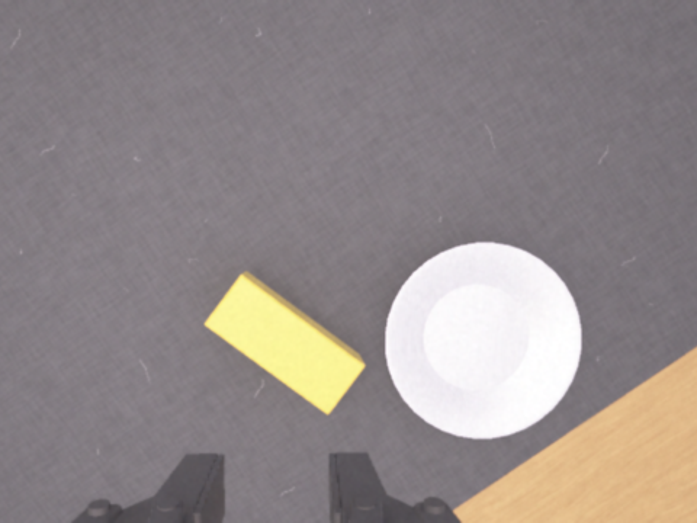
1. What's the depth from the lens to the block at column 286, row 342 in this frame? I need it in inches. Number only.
15.1
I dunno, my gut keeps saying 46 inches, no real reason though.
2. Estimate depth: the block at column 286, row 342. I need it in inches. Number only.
15.1
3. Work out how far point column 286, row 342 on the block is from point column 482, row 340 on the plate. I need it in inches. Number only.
6.3
